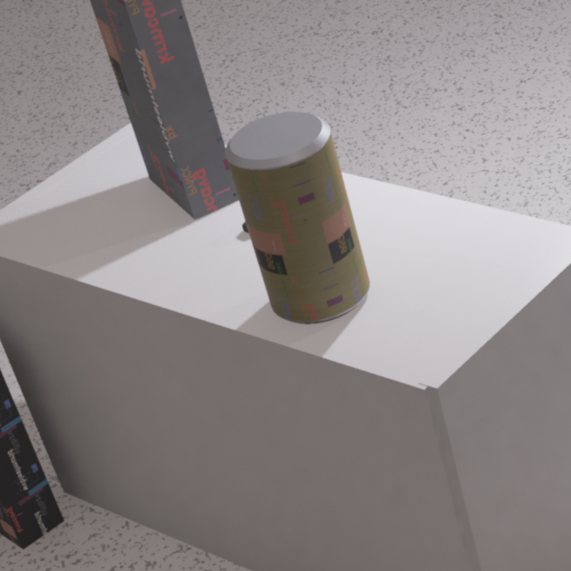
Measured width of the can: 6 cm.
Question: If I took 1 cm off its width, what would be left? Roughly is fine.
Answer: 5 cm

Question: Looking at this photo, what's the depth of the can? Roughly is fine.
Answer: Around 100 cm

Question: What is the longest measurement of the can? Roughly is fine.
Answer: Around 12 cm

